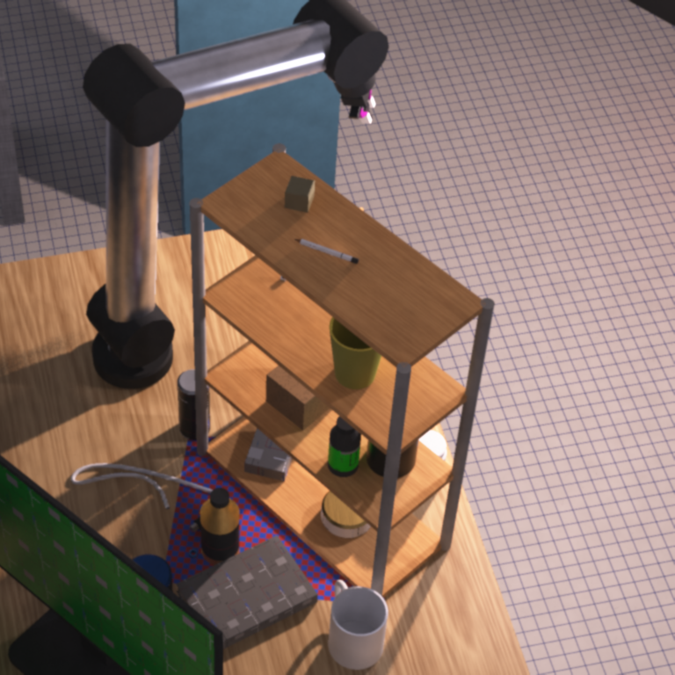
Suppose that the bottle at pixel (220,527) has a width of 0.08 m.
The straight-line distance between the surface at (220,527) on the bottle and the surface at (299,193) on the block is 0.77 m.
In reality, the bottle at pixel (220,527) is 0.08 m wide.
